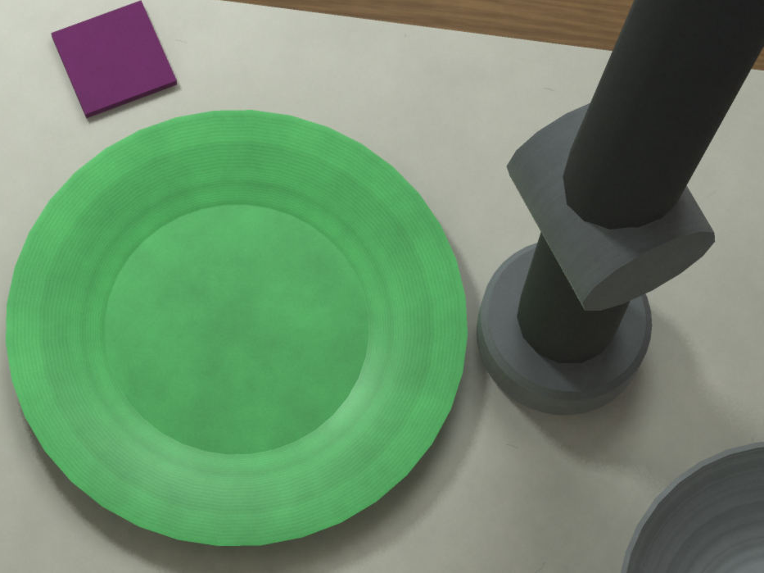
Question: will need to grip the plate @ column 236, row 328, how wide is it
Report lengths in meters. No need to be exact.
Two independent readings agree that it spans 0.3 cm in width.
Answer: 0.3 cm can't be right. It looks like about 0.3 m.

